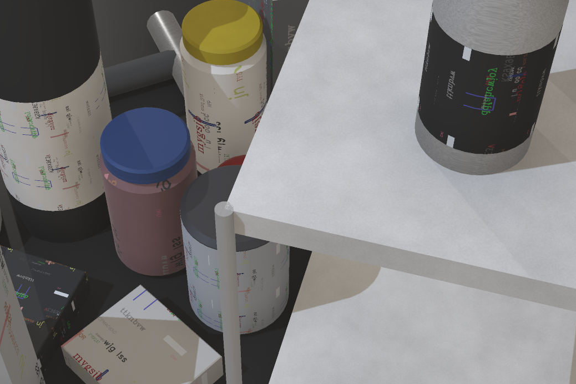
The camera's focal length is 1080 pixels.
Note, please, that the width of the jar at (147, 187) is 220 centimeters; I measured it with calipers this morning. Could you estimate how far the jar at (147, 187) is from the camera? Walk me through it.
220 centimeters can't be right, so I'll go by the picture.
True size ~ 6.0 cm
Endpoints: (106, 200), (189, 184)
Apparent size = sqrt((189 - 106)**2 + (200 - 184)**2) = 85 px
Distance from the camera = focal length * true size / apparent size = 1080 * 6.0 / 85 = 76.2 cm
